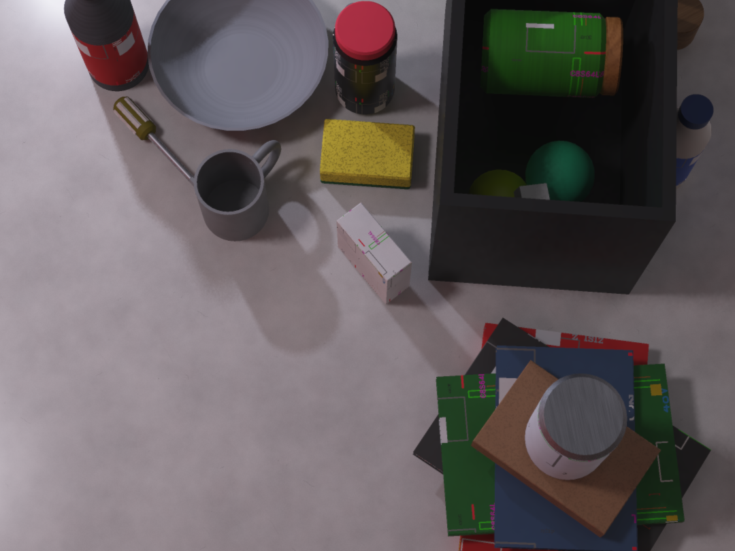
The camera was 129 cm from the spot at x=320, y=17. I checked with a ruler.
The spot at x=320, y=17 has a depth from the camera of 129 cm.
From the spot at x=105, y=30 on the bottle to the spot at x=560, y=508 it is 56 cm.
